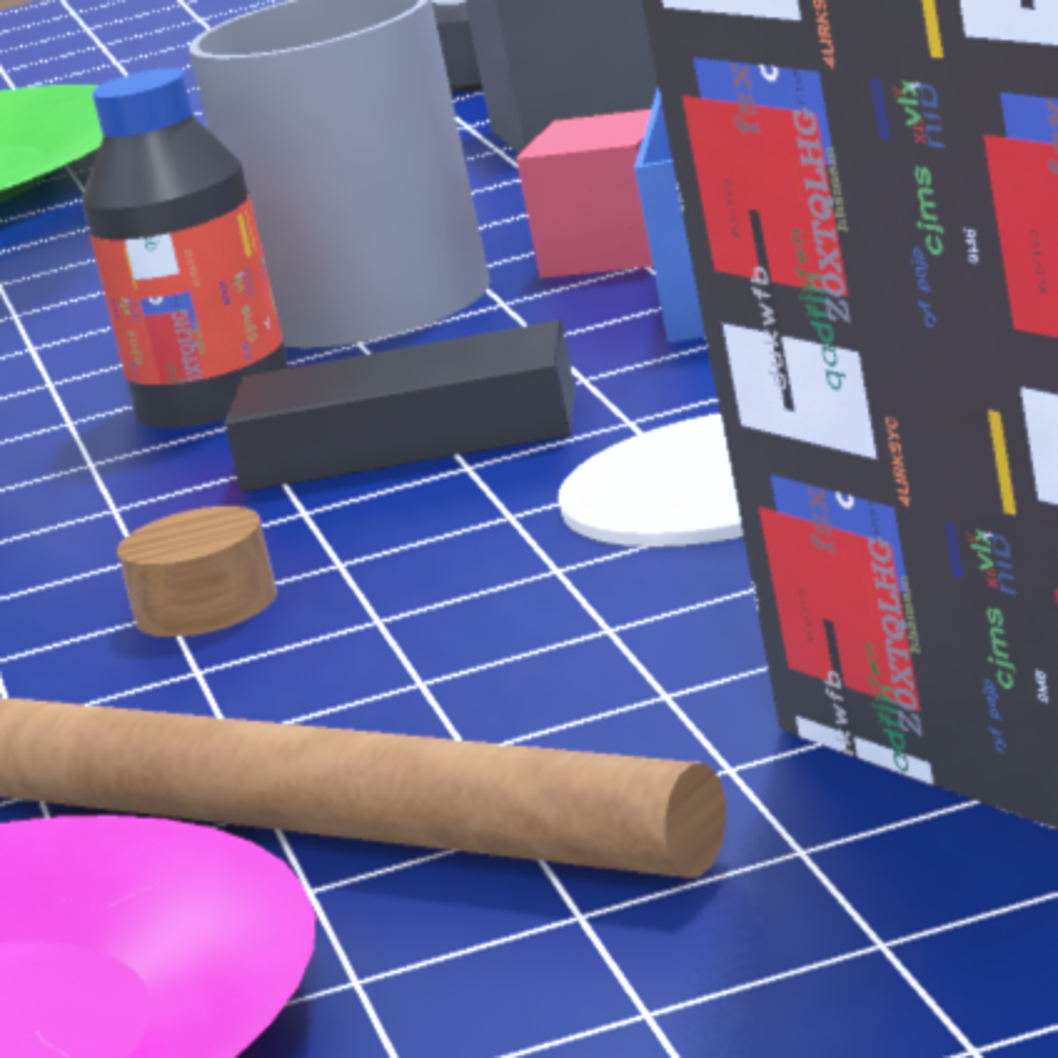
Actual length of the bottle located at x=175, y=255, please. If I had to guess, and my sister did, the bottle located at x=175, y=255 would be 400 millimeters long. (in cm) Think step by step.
Depth ≈ 114.3 cm
Endpoints: (134, 76), (220, 420)
Size in pixels = sqrt((220 - 134)^2 + (420 - 76)^2) = 355 px
Focal length ≈ 3580 px
Actual size = depth * size in pixels / focal length = 114.3 * 355 / 3580 = 11.3 cm
